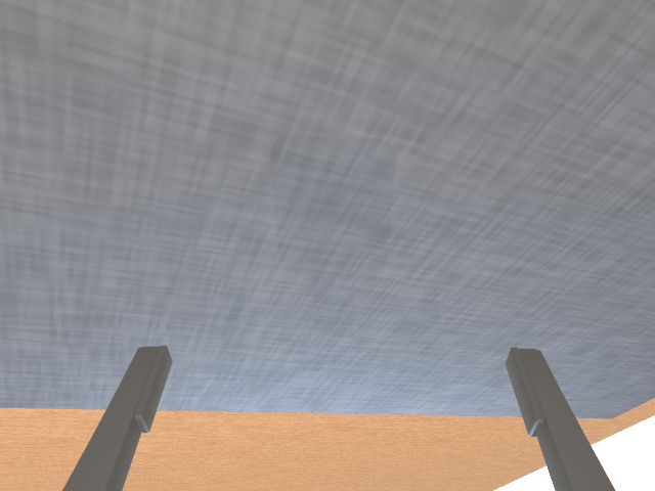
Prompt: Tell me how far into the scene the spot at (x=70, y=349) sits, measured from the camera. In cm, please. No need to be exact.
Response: 27 centimeters

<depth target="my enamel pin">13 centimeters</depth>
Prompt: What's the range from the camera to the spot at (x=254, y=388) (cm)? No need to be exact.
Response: 34 centimeters

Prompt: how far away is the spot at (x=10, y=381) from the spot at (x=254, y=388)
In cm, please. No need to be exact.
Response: 15 centimeters

